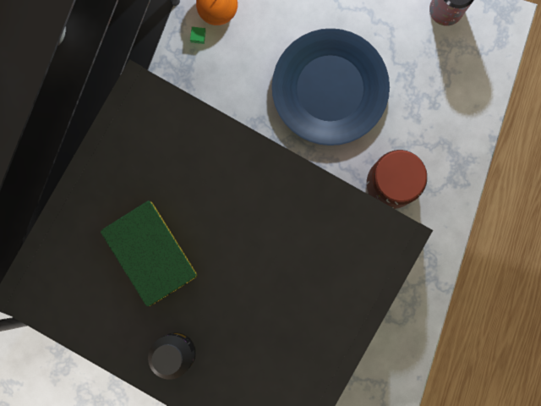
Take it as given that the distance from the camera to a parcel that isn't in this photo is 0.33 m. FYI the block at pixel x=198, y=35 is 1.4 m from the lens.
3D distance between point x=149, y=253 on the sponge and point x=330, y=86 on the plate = 0.47 m
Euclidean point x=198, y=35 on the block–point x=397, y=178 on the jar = 0.28 m
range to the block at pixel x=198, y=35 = 1.4 m
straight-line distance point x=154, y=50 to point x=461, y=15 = 0.34 m
